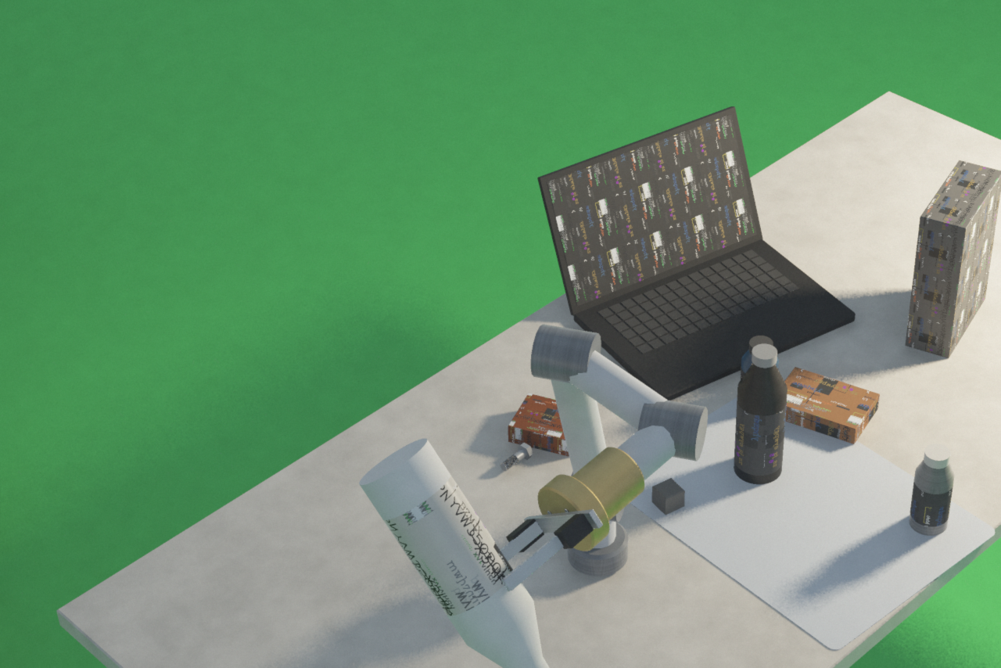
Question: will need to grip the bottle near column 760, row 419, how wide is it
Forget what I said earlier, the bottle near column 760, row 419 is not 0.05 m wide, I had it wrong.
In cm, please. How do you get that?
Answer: Depth ~ 239.5 cm
Edges: (737, 412), (785, 415)
Apparent size = sqrt((785 - 737)**2 + (415 - 412)**2) = 48 px
Focal length ~ 1970 px
True size = depth * apparent size / focal length = 239.5 * 48 / 1970 = 5.8 cm
